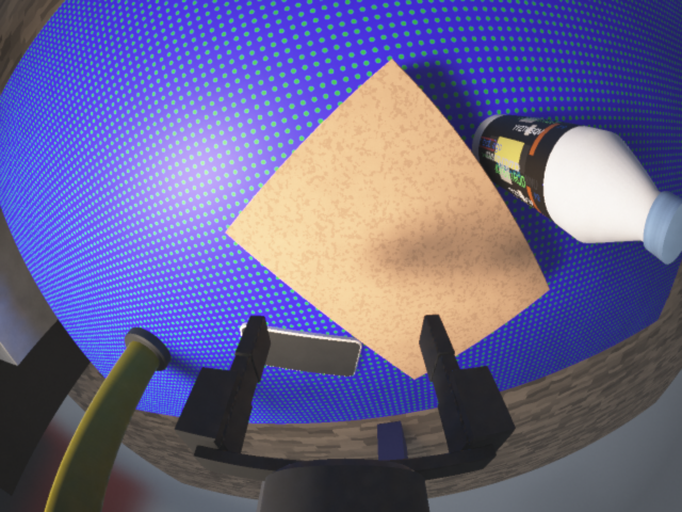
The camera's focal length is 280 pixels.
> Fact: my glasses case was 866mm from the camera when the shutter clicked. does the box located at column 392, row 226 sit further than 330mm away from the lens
no
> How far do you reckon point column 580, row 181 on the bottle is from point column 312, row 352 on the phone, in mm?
around 331mm
